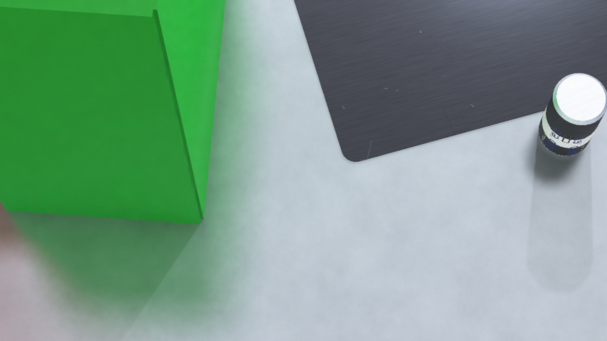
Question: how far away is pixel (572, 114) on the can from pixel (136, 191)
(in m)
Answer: Approx. 0.5 meters.

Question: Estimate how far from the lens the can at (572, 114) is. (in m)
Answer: Approx. 1.8 meters.

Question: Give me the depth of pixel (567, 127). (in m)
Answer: Approx. 1.8 meters.

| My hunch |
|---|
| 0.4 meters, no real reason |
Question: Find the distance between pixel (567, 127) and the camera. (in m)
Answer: Approx. 1.8 meters.

